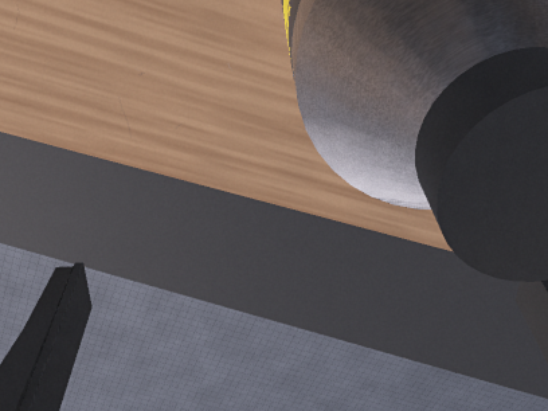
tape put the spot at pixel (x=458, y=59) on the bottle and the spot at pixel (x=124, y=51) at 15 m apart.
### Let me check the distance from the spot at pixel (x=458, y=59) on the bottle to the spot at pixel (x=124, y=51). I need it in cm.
15 m can't be right. It looks like about 15.1 cm.

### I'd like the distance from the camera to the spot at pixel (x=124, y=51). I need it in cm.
21.9 cm.

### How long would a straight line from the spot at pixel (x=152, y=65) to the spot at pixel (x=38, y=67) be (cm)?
3.9 cm.

